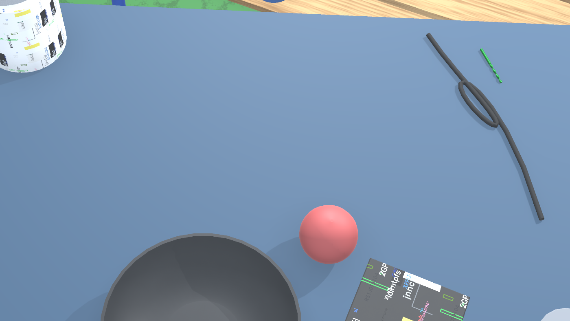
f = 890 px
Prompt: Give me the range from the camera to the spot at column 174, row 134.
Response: 37.1 in

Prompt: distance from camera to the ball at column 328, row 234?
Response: 32.7 in

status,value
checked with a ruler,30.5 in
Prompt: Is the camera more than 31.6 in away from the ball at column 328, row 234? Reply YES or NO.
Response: NO

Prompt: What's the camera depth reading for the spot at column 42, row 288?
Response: 30.9 in

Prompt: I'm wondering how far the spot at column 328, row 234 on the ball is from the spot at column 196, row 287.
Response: 5 in

